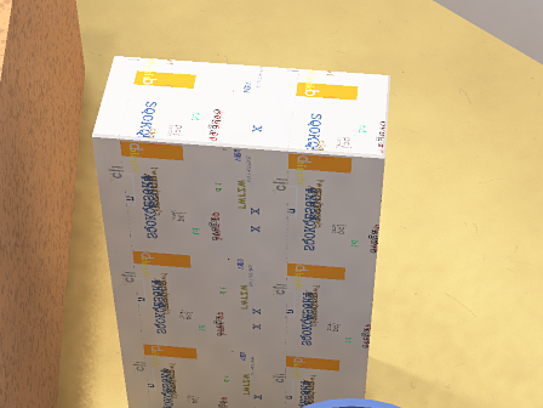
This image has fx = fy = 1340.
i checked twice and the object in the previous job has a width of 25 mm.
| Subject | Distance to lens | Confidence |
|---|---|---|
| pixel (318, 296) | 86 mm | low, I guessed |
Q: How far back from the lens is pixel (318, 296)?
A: 489 mm
